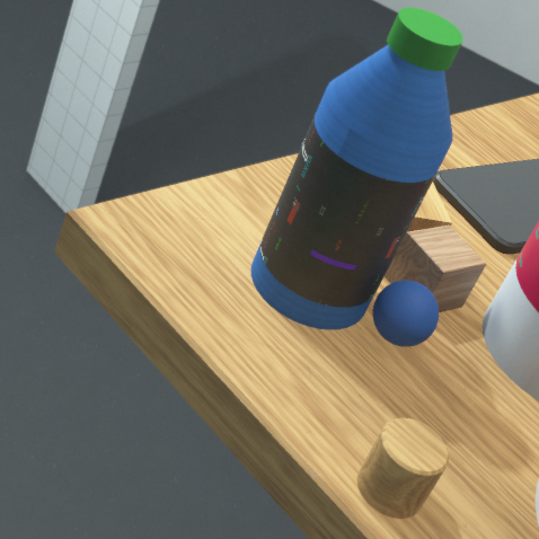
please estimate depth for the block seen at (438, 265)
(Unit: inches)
22.1 inches

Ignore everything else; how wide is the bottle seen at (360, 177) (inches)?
2.3 inches

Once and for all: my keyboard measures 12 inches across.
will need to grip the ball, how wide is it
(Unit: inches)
1.2 inches

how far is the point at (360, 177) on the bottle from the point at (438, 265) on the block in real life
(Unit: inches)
3.6 inches

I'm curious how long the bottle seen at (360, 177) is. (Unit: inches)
6.2 inches

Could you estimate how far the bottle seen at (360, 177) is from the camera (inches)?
19.4 inches

